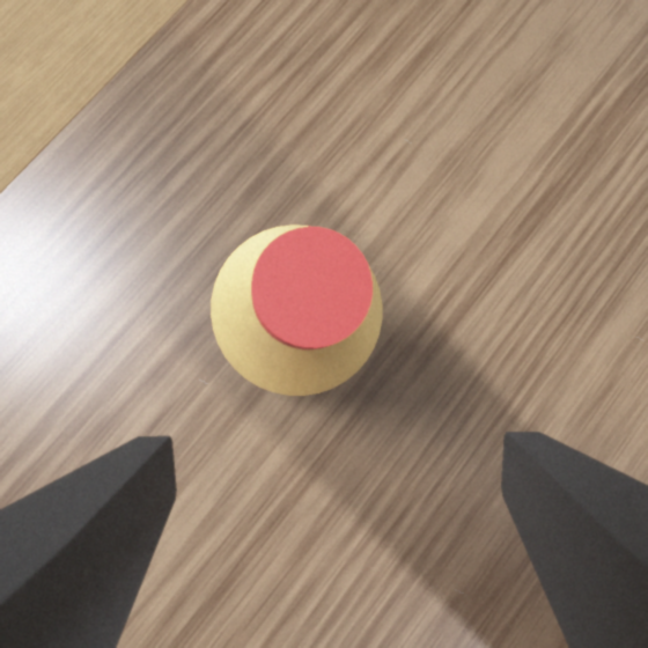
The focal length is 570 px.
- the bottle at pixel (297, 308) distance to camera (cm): 14
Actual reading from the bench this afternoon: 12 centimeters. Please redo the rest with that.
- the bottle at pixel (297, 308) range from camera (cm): 12
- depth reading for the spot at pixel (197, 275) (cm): 25
